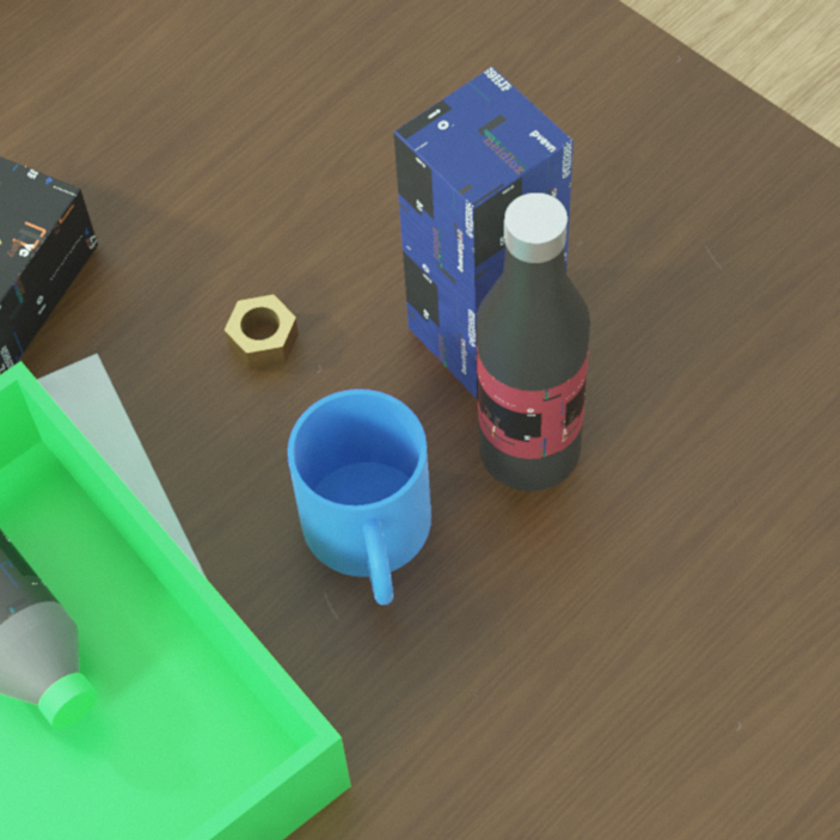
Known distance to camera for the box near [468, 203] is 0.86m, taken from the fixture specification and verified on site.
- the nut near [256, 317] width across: 0.04m
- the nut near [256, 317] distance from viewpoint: 1.03m
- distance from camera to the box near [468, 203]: 0.86m
